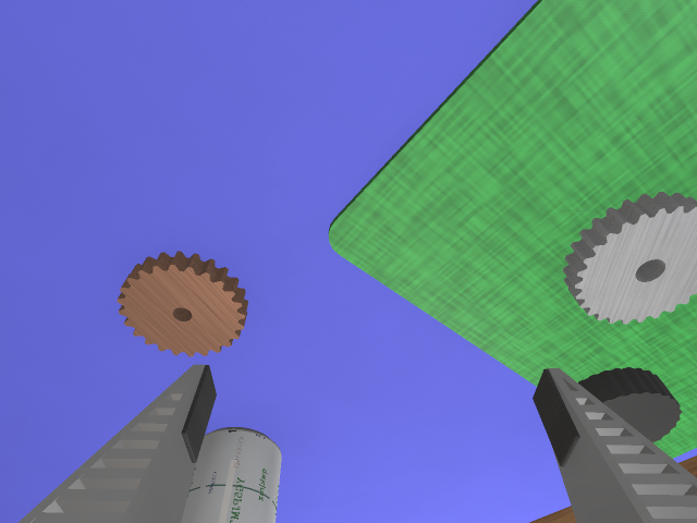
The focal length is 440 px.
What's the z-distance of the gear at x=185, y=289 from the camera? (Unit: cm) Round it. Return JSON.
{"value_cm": 18}
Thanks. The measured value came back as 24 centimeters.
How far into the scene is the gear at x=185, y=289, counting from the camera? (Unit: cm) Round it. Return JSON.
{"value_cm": 24}
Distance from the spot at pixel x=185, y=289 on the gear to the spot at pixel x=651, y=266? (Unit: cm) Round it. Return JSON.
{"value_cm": 26}
